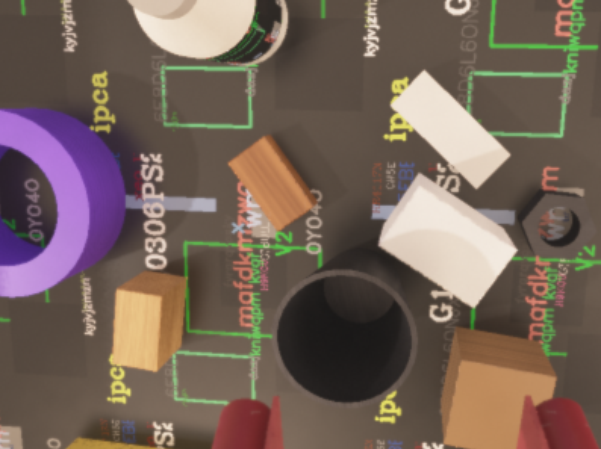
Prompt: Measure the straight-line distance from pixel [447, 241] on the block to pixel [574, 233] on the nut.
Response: 3.6 inches

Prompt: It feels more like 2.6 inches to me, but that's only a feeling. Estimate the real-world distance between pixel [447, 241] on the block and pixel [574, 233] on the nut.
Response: 3.6 inches

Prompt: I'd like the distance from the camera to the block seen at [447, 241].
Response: 13.3 inches

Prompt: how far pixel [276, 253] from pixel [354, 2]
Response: 6.6 inches

